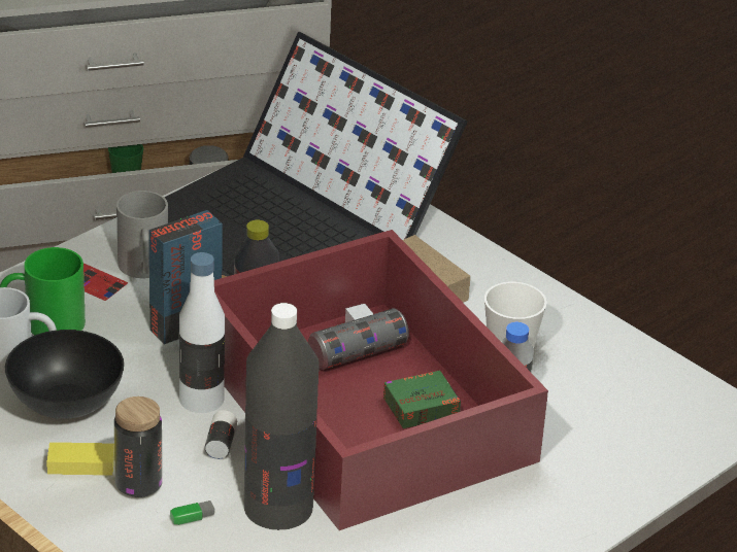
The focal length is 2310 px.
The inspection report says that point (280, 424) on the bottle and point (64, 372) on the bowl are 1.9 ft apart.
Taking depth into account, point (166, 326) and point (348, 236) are 1.5 ft apart.
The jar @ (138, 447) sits 12.3 ft from the camera.
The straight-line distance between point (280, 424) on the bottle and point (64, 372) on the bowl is 1.9 ft.
